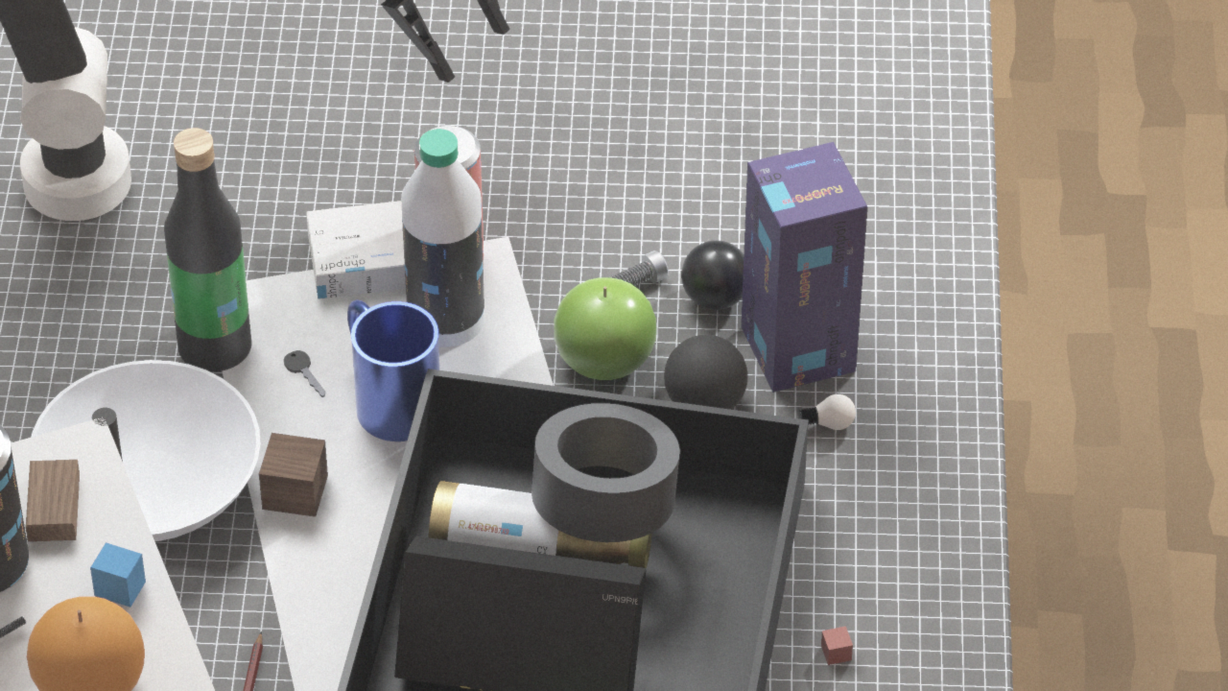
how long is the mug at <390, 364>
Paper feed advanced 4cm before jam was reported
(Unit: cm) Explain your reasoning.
Depth ≈ 315.4 cm
Edge pixels: (391, 302), (399, 440)
Span in the image = √((399 − 391)² + (440 − 302)²) = 138 px
Focal length ≈ 4000 px
Actual span = depth × span in the image ÷ focal length = 315.4 × 138 ÷ 4000 = 10.9 cm
